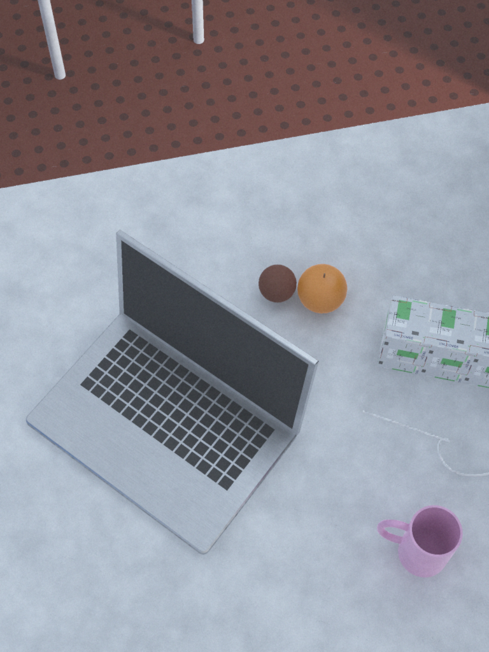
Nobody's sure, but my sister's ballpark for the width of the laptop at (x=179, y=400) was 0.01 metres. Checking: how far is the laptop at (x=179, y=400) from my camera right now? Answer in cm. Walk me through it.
Physical size ≈ 32.1 cm
Edge pixels: (90, 345), (273, 466)
Size in the image = sqrt((273 - 90)^2 + (466 - 345)^2) = 219 px
Focal length ≈ 1050 px
Depth = focal length * physical size / size in the image = 1050 * 32.1 / 219 = 153.9 cm
